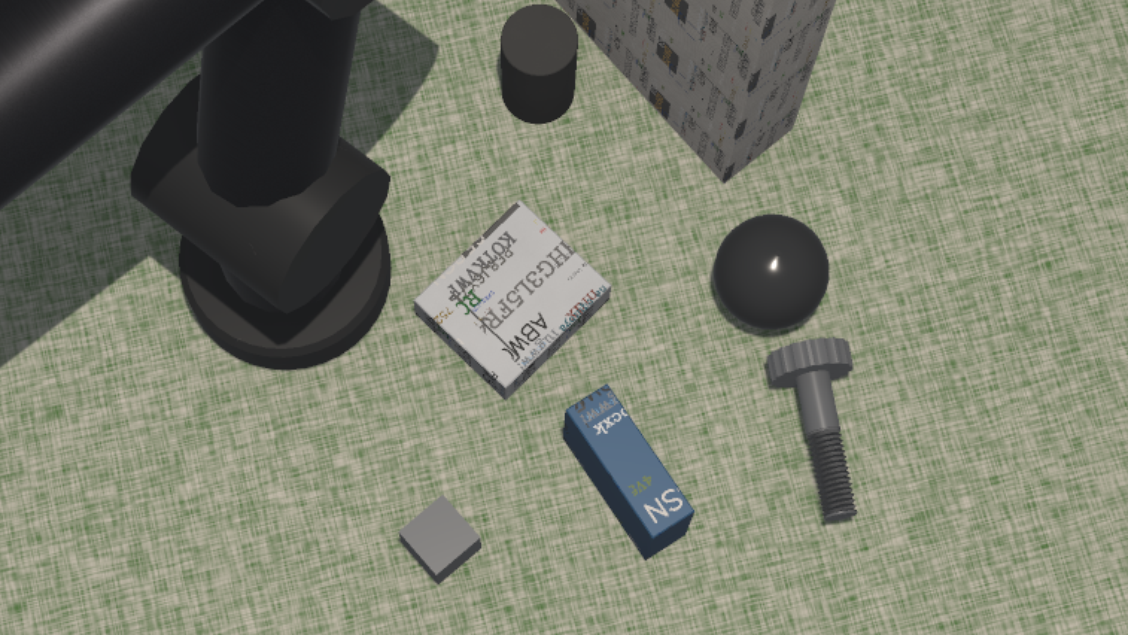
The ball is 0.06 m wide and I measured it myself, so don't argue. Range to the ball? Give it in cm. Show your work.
Real size = 6.0 cm (your figure)
Edges: (714, 272), (829, 272)
Apparent size = 829 - 714 = 115 px
Focal length ~ 2130 px
Depth = focal length * real size / apparent size = 2130 * 6.0 / 115 = 111.1 cm
